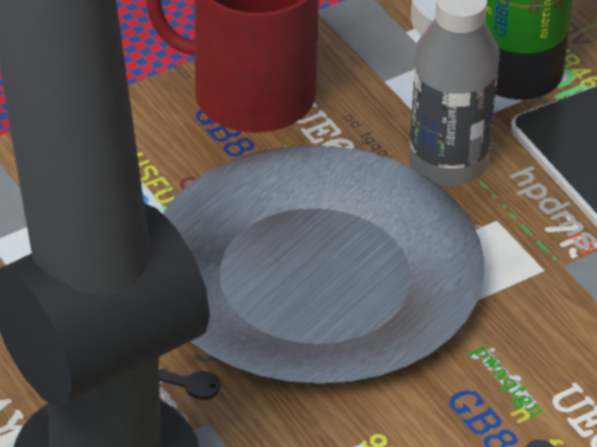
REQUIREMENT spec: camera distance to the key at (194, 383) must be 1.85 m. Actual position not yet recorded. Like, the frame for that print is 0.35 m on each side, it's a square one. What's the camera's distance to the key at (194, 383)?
Approx. 1.67 m
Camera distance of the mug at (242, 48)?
Approx. 1.78 m
